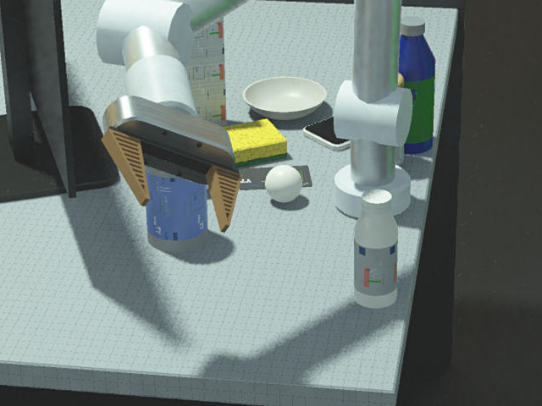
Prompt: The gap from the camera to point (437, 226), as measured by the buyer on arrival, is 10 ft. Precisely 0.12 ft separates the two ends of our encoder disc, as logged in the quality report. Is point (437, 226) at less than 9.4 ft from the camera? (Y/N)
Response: N

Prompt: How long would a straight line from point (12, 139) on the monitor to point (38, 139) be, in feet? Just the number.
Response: 0.2

